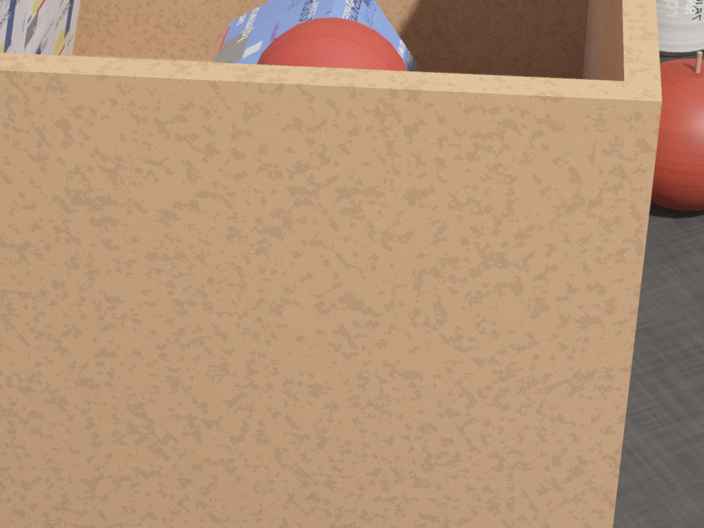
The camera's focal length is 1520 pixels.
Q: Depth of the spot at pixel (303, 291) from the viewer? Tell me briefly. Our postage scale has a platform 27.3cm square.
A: Somewhere near 45.9cm.
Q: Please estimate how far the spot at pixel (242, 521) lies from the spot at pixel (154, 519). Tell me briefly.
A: Estimated: 3.1cm.
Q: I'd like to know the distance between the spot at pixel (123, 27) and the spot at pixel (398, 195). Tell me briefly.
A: I get 46.7cm.
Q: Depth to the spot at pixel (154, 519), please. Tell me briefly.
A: Somewhere near 52.8cm.
